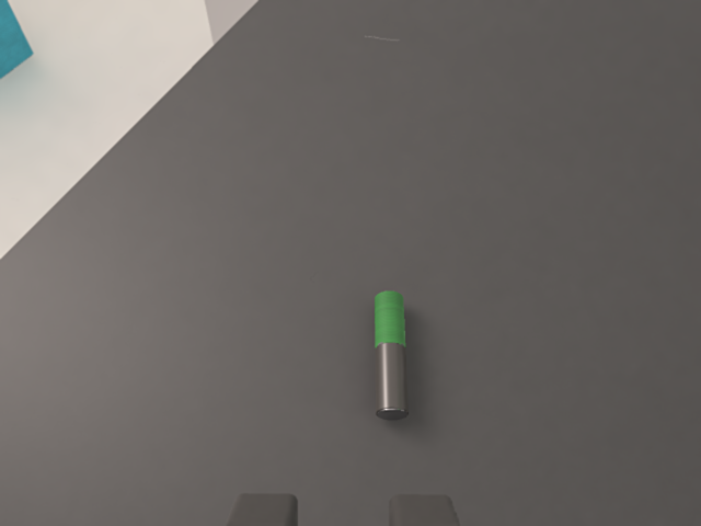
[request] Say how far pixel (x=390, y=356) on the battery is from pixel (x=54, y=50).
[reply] Somewhere around 198.1 cm.
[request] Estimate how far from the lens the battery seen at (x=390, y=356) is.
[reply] The camera is 18.2 cm from the battery seen at (x=390, y=356).
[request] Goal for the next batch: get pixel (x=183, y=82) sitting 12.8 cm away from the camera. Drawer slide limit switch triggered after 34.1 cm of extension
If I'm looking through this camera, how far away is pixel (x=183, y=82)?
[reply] That's 28.4 cm.
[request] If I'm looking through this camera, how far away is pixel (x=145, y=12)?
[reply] It's roughly 190.5 cm from the lens.
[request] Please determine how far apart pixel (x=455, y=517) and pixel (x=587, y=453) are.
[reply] It's about 11.9 cm.
